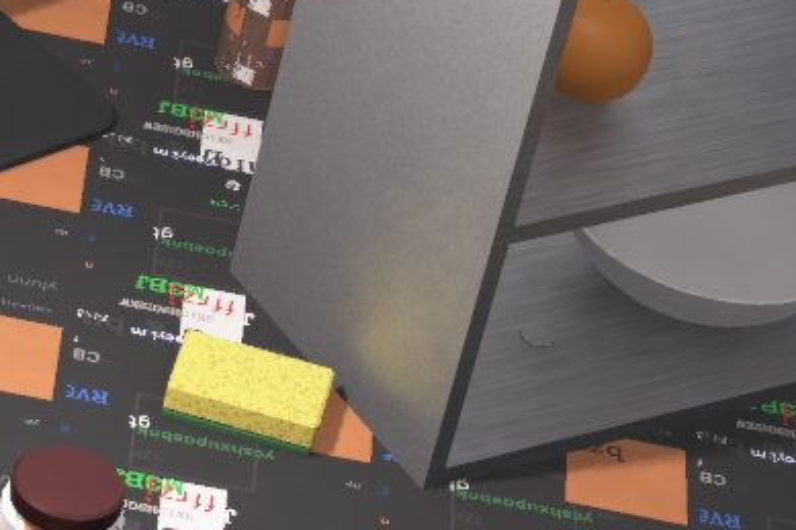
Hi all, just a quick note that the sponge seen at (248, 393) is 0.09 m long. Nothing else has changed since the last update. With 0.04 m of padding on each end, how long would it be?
It works out to 0.17 m.
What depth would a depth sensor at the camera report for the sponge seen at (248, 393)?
That's 2.88 m.
